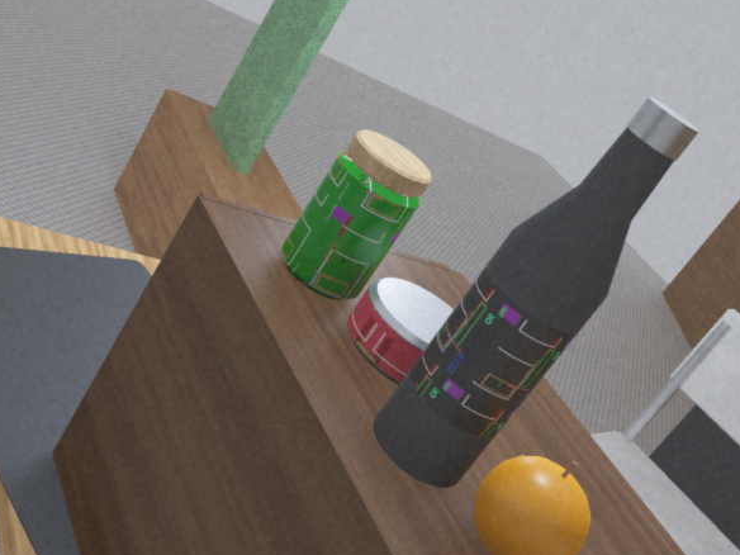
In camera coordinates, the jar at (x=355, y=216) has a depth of 614 mm.
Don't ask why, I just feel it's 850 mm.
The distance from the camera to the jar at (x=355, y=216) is 614 mm.
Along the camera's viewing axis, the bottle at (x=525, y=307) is 480 mm out.
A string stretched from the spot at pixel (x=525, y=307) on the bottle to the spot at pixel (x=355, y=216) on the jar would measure 169 mm.
